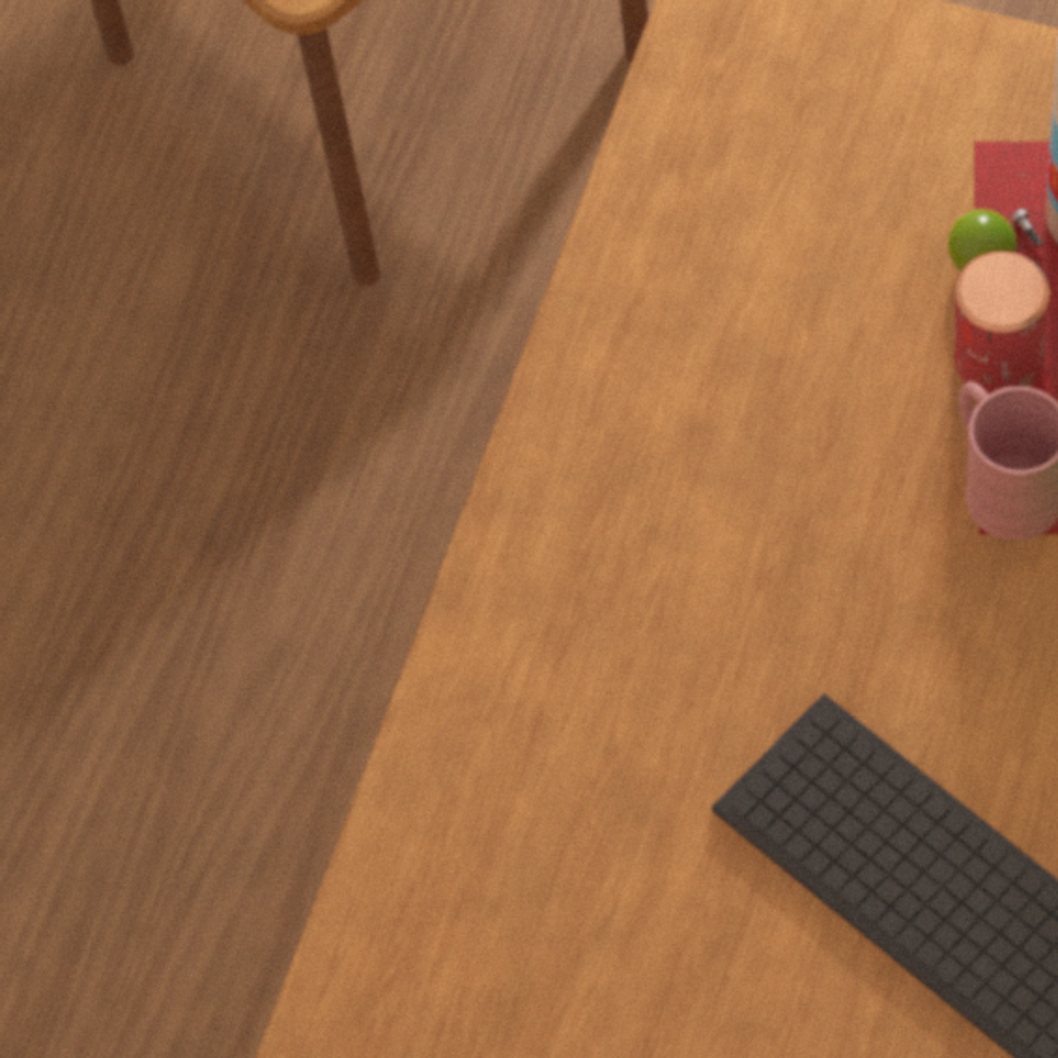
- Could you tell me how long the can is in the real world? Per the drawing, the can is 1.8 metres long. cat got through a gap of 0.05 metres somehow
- 1.8 metres can't be right. It looks like about 0.11 metres.
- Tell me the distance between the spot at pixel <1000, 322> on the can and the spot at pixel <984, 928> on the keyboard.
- 0.49 metres
